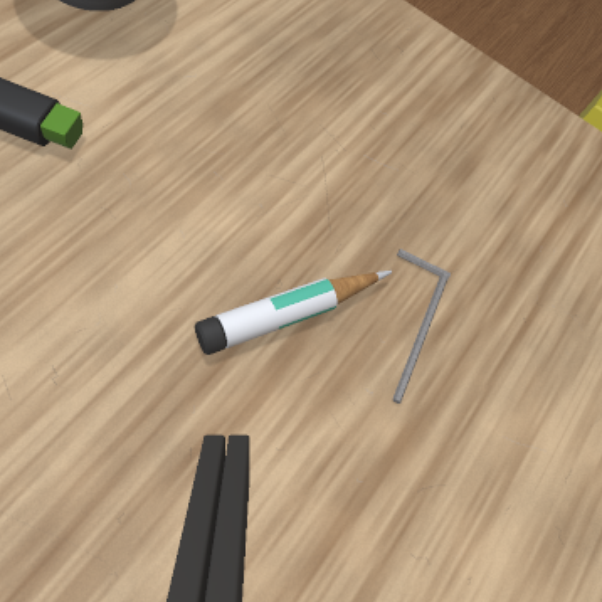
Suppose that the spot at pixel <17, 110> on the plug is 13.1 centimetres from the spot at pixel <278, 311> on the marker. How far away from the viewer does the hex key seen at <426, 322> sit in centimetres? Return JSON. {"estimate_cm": 21.9}
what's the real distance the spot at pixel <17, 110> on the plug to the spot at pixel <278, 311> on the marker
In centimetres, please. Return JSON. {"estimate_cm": 13.1}
